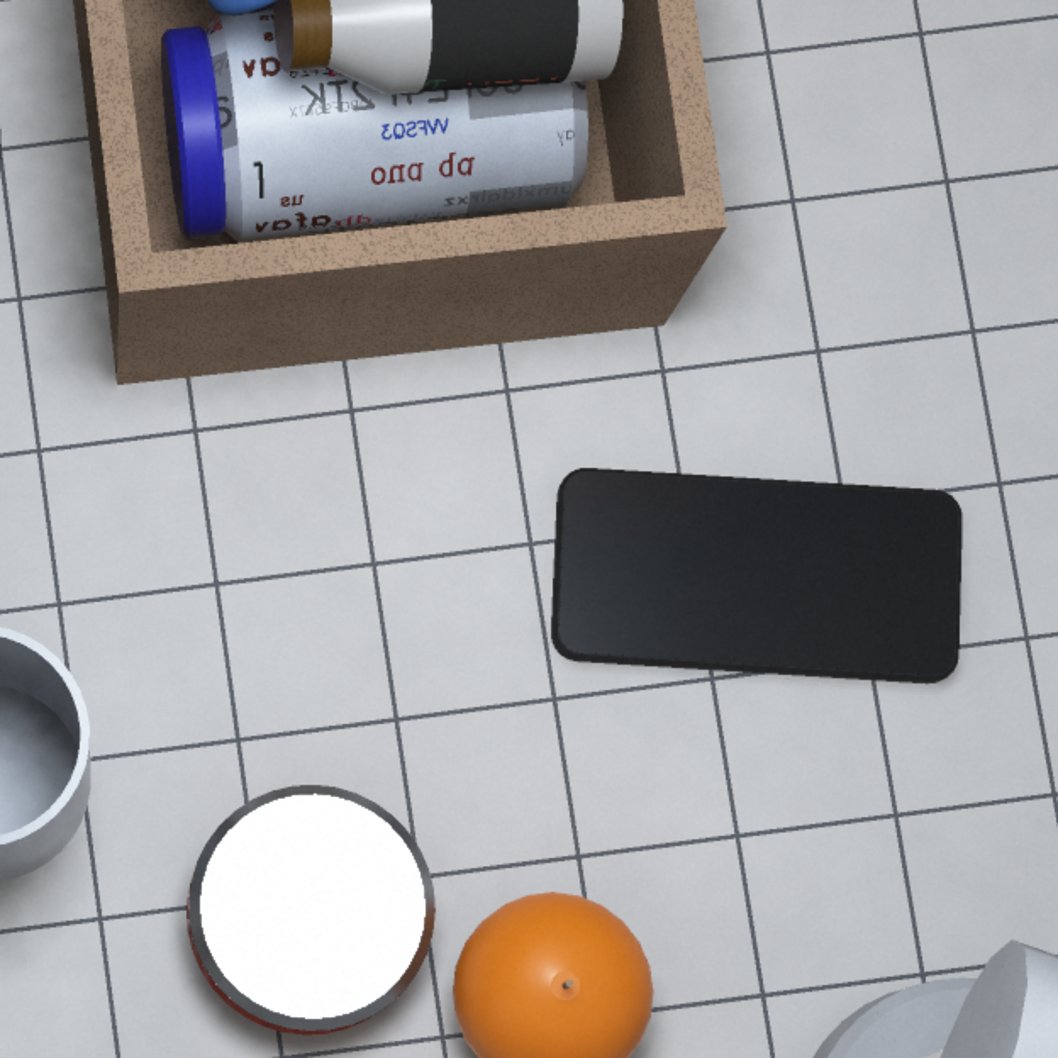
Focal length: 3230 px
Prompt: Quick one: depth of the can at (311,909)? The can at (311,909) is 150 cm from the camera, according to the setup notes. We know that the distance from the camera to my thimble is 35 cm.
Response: 150 cm

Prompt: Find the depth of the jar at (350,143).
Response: 149.6 cm

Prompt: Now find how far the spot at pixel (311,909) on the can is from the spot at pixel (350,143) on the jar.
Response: 35.5 cm

